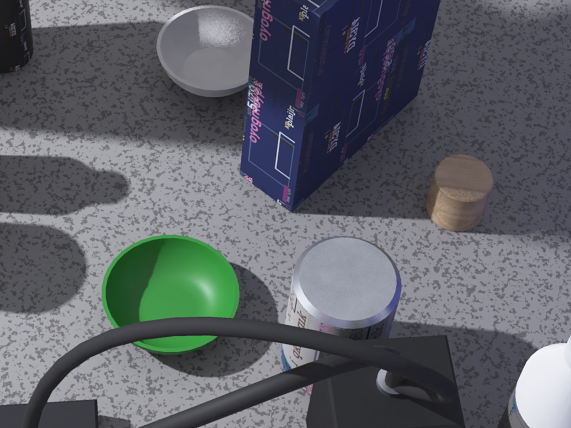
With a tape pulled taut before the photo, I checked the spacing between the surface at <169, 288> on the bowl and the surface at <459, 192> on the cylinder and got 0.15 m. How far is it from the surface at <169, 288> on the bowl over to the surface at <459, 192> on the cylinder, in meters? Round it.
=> 0.15 m.
